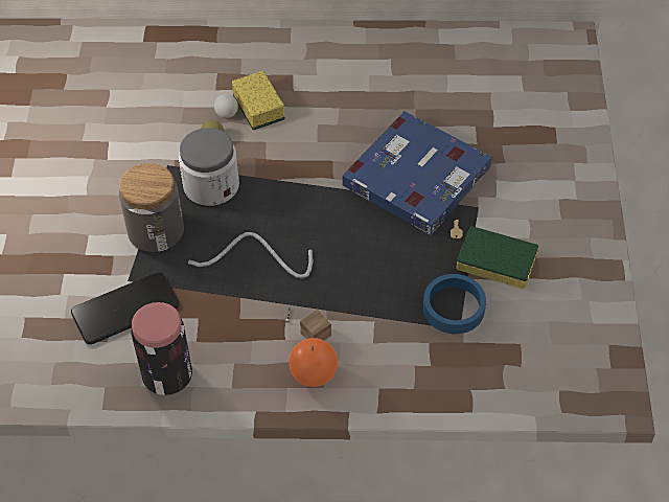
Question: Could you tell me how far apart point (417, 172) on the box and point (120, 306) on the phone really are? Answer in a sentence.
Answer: Measured in 3D, the distance from point (417, 172) on the box to point (120, 306) on the phone is 1.7ft.

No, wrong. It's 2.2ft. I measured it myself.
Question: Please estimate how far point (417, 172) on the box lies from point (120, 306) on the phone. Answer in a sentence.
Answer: The 3D distance between point (417, 172) on the box and point (120, 306) on the phone comes to 2.2ft.

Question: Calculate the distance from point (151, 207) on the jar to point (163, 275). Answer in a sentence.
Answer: The 3D distance between point (151, 207) on the jar and point (163, 275) comes to 0.5ft.

